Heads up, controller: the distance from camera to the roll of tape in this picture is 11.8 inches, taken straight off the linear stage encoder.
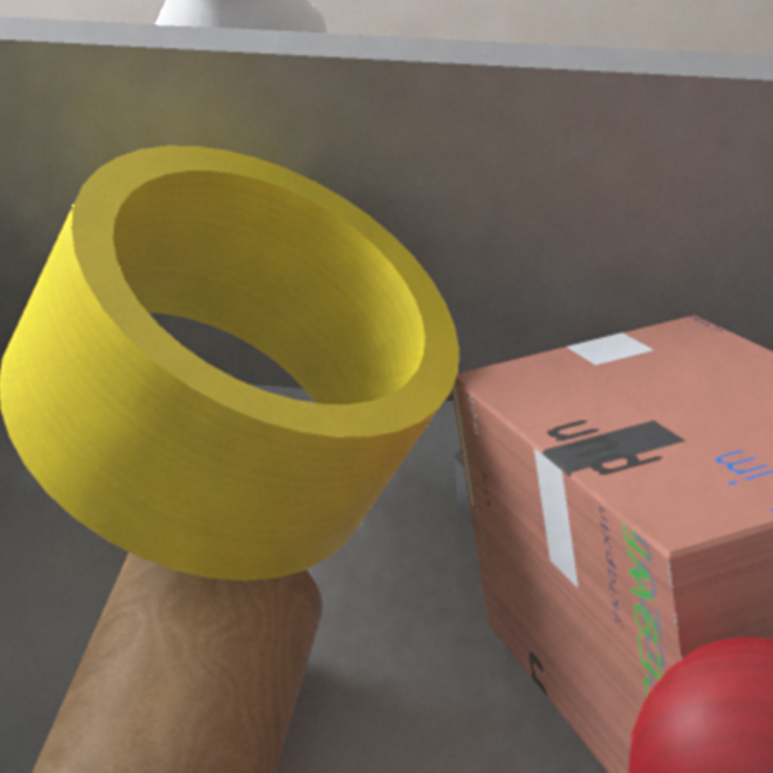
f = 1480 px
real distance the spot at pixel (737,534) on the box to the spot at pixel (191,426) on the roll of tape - 4.5 inches
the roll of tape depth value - 11.8 inches
